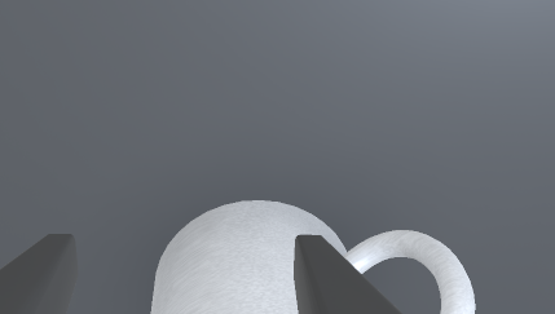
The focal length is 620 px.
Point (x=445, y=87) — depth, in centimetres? 25.2 cm
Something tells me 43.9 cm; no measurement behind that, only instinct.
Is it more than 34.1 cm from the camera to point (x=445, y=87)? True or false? false
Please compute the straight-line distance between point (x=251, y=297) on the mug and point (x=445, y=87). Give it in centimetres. 11.5 cm
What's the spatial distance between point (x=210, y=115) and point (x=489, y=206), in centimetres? 12.6 cm
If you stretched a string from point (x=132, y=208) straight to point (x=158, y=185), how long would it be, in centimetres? 1.5 cm
